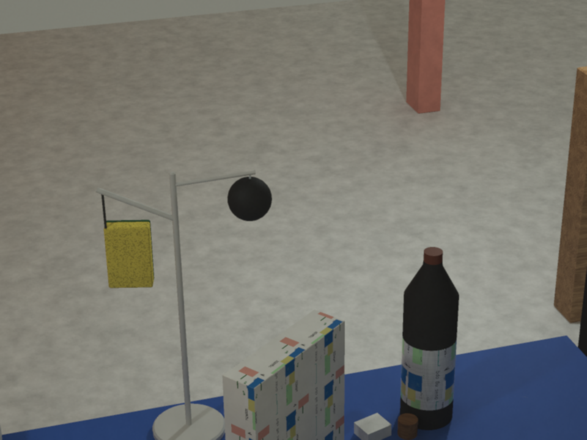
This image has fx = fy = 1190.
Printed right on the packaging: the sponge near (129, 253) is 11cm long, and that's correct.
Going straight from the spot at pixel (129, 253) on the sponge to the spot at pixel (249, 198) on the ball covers 22cm.
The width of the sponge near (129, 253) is 7cm.
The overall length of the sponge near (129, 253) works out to 11cm.
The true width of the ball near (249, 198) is 7cm.
